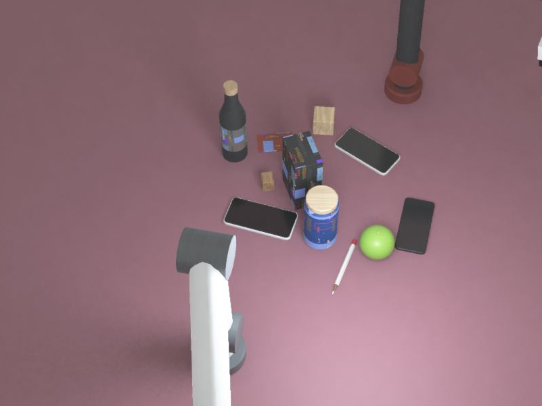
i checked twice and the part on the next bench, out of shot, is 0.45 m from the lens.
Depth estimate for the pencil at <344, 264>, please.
Roughly 2.15 m.
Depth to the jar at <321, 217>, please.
Around 2.08 m.
